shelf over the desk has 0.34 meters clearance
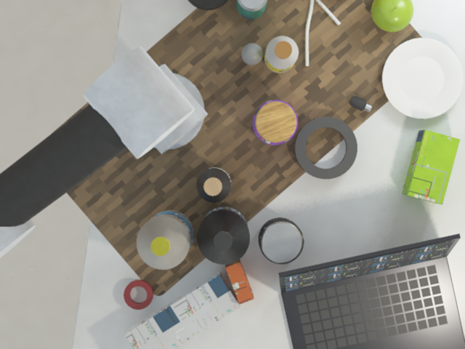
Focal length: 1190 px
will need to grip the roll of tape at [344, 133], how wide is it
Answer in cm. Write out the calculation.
Depth ≈ 217.1 cm
Edge pixels: (294, 148), (357, 148)
Span in the image = 357 - 294 = 63 px
True span = depth * span in the image / focal length = 217.1 * 63 / 1190 = 11.5 cm
